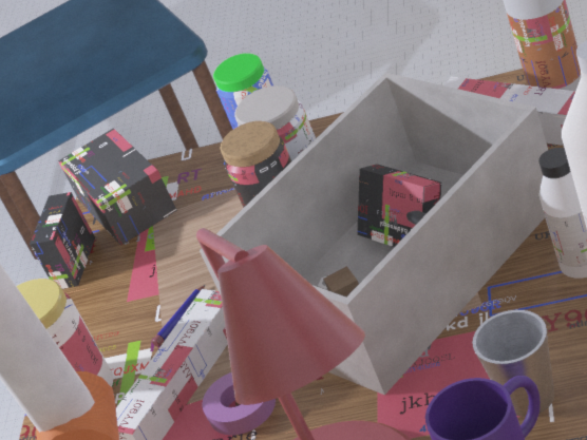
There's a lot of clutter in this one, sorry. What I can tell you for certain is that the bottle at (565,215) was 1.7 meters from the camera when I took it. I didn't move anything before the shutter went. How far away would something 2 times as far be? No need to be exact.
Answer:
That would be 3.4 meters.
